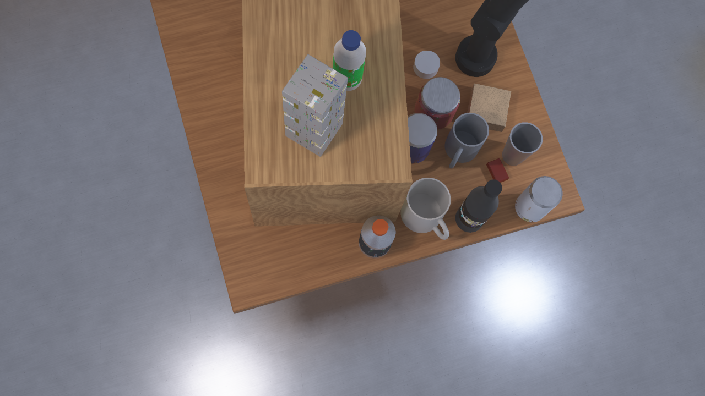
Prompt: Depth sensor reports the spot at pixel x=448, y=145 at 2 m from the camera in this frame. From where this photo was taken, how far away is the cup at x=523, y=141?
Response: ~2.01 m

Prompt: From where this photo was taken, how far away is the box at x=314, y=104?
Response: ~1.44 m

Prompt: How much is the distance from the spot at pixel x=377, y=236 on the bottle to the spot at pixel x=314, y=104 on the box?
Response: ~0.48 m

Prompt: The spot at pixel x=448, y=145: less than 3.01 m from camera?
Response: yes

